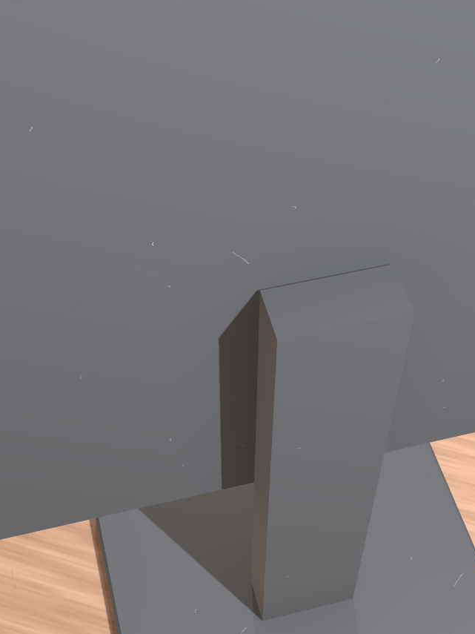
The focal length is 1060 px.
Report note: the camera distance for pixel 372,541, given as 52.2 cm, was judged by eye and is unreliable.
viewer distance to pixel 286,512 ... 51.1 cm.
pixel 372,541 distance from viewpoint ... 64.1 cm.
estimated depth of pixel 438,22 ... 33.3 cm.
